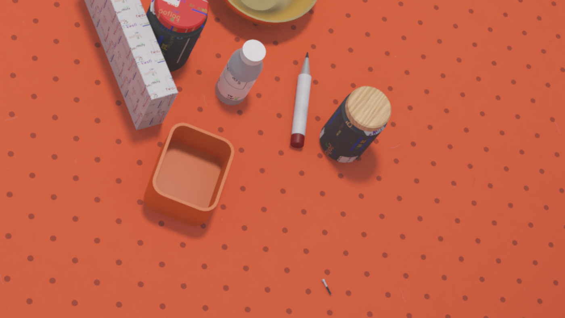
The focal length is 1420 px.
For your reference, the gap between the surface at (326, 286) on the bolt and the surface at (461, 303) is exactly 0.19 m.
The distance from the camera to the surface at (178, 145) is 1.86 m.
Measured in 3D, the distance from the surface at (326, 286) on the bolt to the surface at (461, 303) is 0.19 m.
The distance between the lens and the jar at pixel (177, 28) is 1.78 m.
